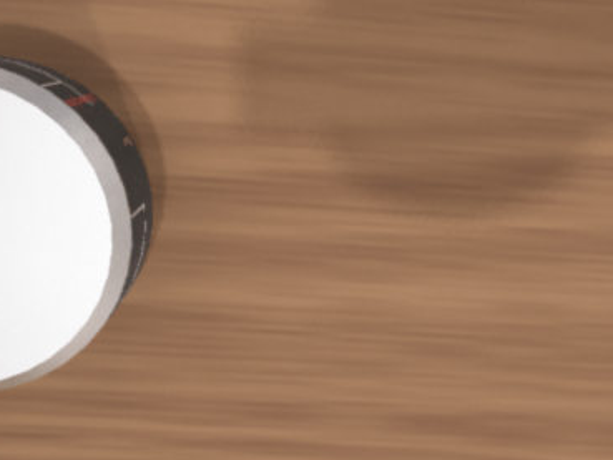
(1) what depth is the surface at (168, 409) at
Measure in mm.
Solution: 257 millimeters
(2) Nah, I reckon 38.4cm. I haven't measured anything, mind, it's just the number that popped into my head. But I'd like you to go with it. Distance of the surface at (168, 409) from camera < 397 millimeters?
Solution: Yes
